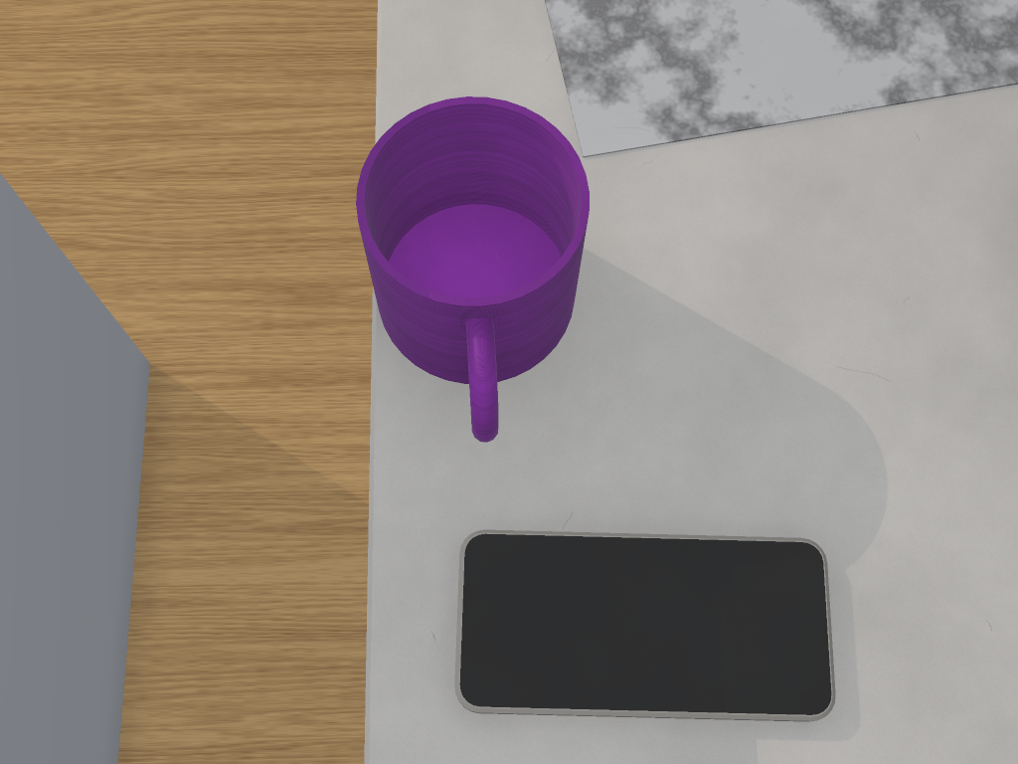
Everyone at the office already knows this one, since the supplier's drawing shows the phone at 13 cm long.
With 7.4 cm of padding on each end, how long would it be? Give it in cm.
27.8
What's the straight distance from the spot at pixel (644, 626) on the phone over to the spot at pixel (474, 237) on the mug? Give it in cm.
16.2
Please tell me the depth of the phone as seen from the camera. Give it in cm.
42
